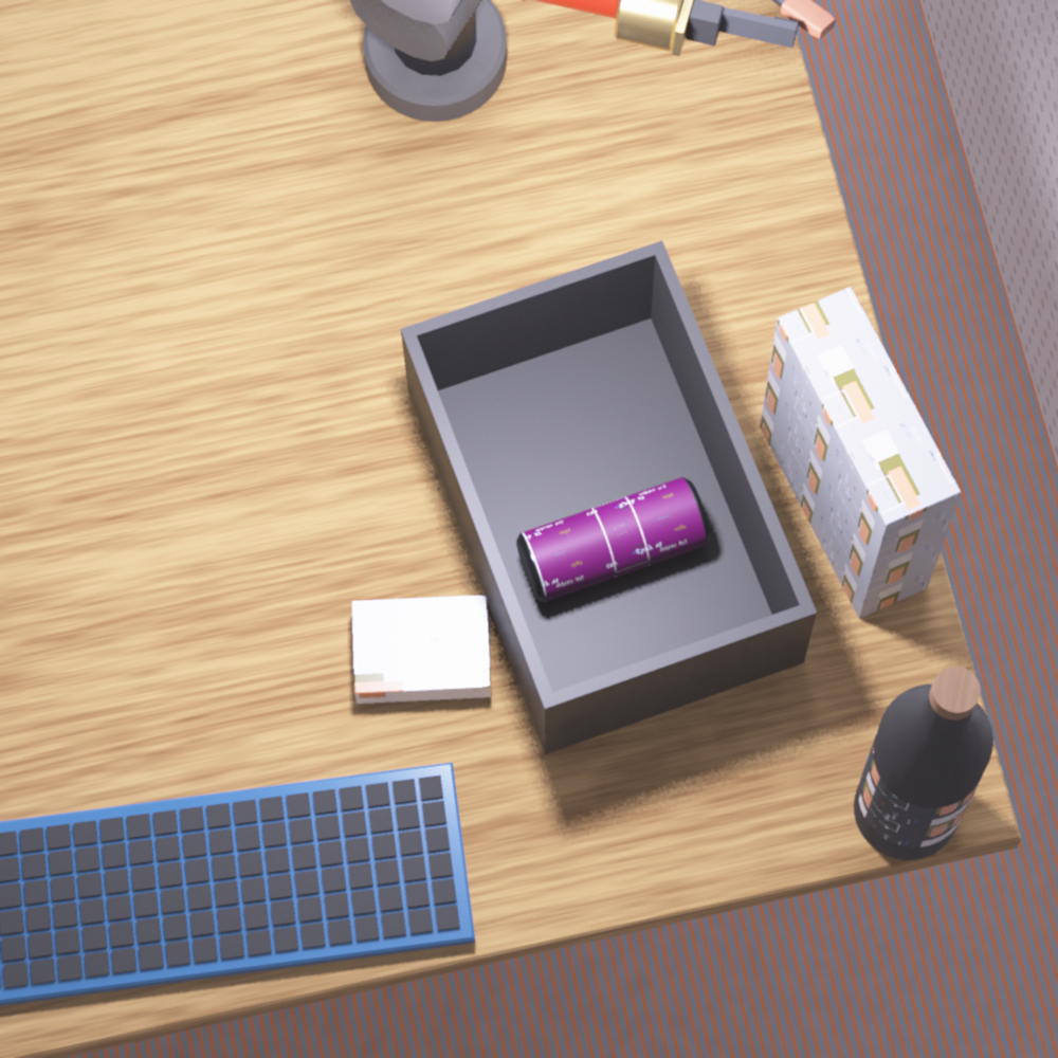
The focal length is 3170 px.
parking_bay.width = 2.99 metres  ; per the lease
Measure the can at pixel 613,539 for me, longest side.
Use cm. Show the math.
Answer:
Distance ≈ 228.1 cm
Opposite edges: (523, 570), (703, 507)
Span in the image = √((703 - 523)² + (570 - 507)²) = 191 px
Actual span = distance × span in the image / focal length = 228.1 × 191 / 3170 = 13.7 cm
